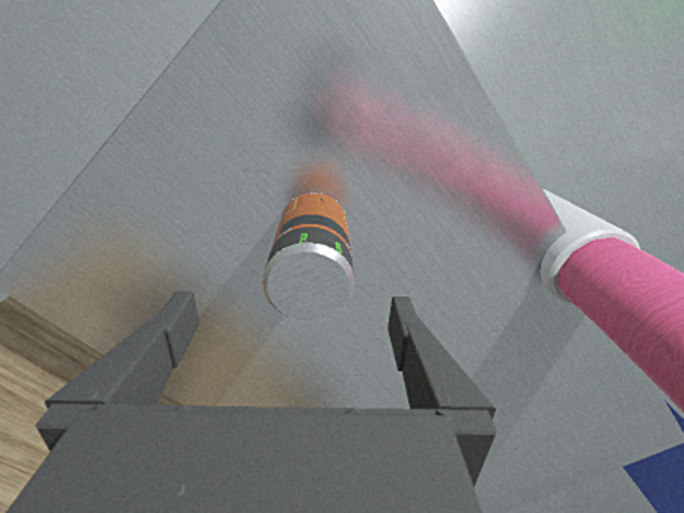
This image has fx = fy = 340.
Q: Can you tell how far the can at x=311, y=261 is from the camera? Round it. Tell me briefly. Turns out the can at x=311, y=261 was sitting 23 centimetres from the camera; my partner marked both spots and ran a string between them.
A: From what you told me, 23 centimetres.
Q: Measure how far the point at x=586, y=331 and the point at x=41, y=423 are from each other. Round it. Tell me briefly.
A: I get 51 centimetres.
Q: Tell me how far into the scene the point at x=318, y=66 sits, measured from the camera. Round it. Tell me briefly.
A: The camera is 28 centimetres from the point at x=318, y=66.
